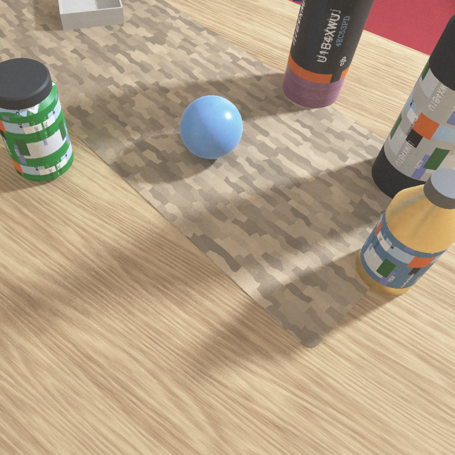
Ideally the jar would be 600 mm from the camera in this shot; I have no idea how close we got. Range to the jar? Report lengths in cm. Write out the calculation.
Actual size: about 12.9 cm
Opposite edges: (6, 60), (57, 176)
Size in the image = sqrt((57 - 6)^2 + (176 - 60)^2) = 127 px
Focal length: about 460 px
Depth = focal length * actual size / size in the image = 460 * 12.9 / 127 = 46.7 cm
